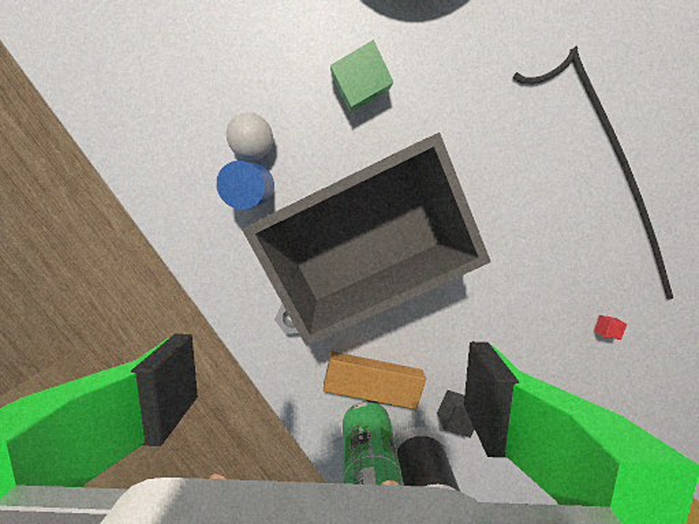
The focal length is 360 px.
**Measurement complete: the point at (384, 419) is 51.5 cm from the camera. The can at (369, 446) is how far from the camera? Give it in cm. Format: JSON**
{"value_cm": 45.2}

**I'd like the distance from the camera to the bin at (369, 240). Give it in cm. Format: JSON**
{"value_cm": 48.9}

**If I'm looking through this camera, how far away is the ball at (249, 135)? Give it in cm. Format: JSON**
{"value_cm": 40.9}

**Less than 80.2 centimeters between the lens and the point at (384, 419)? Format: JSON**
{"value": true}

